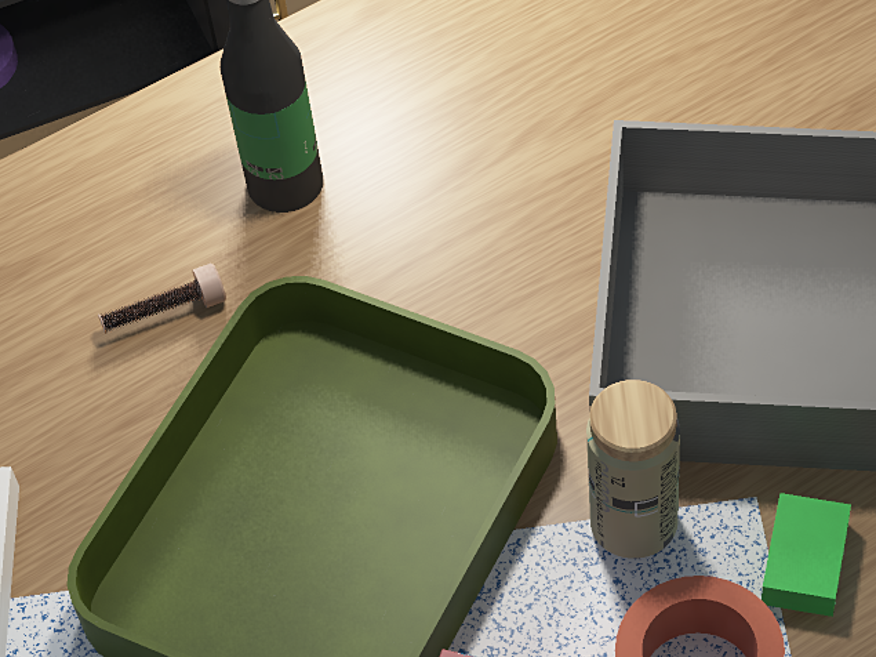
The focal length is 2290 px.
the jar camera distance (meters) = 1.49
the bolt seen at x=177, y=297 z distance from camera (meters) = 1.7
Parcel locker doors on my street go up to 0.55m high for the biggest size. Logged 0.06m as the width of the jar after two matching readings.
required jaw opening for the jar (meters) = 0.06
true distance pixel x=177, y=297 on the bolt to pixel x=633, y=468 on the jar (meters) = 0.42
